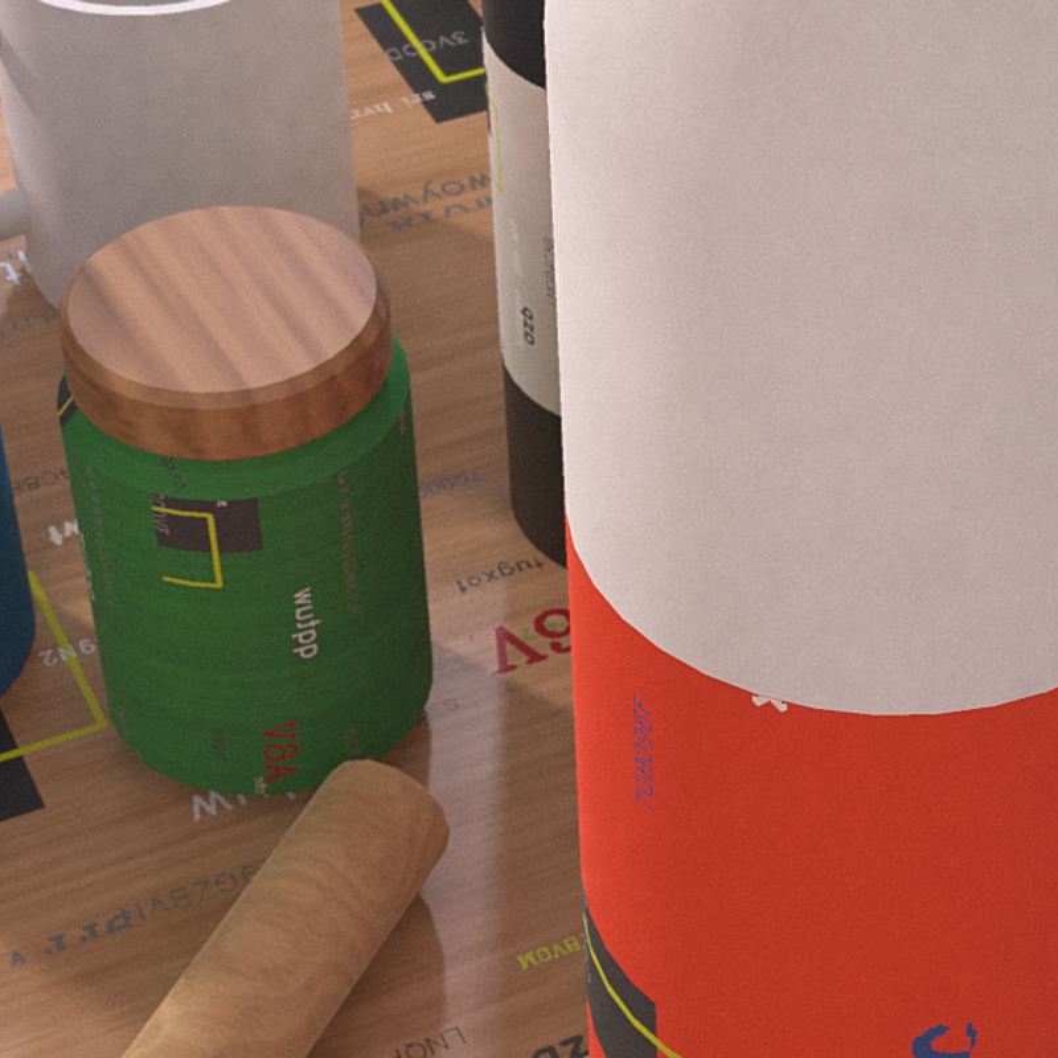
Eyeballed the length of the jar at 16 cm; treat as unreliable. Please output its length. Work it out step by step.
Distance ≈ 61.3 cm
Endpoints: (203, 210), (300, 790)
Size in pixels = sqrt((300 - 203)^2 + (790 - 210)^2) = 588 px
Focal length ≈ 3400 px
Physical size = distance * size in pixels / focal length = 61.3 * 588 / 3400 = 10.6 cm
